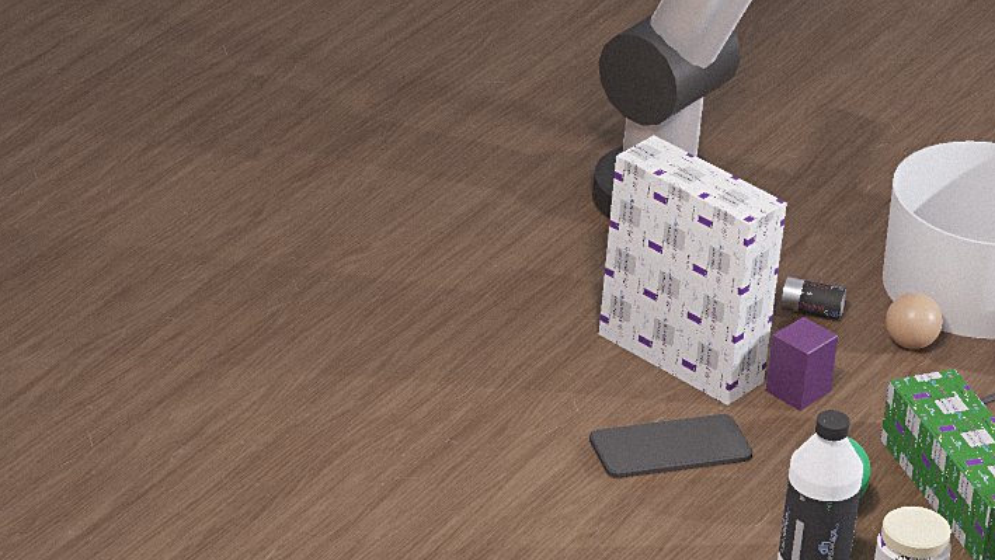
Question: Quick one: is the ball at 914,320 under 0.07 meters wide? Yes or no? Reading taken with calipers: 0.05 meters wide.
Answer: yes

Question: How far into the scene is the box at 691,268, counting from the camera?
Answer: 3.38 meters

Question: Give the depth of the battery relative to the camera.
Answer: 3.53 meters

